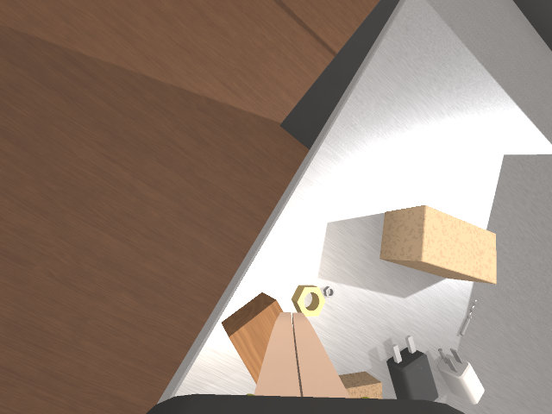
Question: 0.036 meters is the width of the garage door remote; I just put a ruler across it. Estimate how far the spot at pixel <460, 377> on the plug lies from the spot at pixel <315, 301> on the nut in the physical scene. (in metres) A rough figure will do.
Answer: Somewhere around 0.19 meters.

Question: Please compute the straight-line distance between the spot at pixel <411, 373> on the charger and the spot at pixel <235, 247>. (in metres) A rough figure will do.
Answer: The distance is about 0.91 meters.

